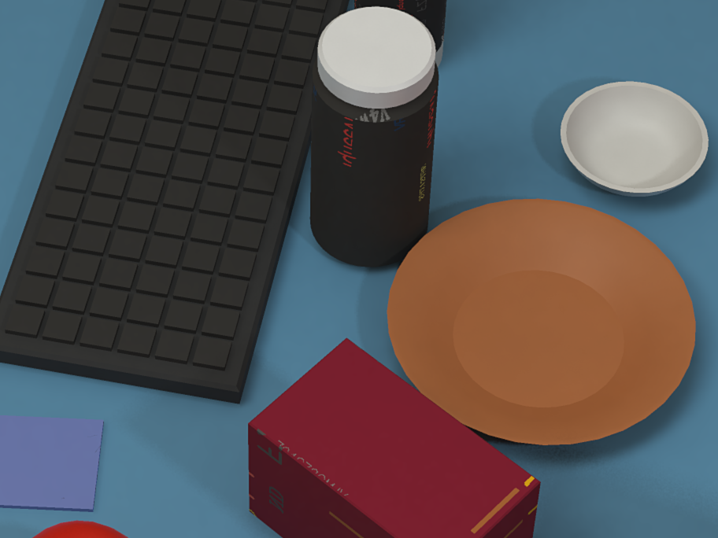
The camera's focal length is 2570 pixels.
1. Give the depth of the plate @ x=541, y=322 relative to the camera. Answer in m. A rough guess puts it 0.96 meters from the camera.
The plate @ x=541, y=322 is at a depth of 1.29 meters.
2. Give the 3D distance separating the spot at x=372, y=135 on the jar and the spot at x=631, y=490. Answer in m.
A straight line from the spot at x=372, y=135 on the jar to the spot at x=631, y=490 would be 0.21 meters long.
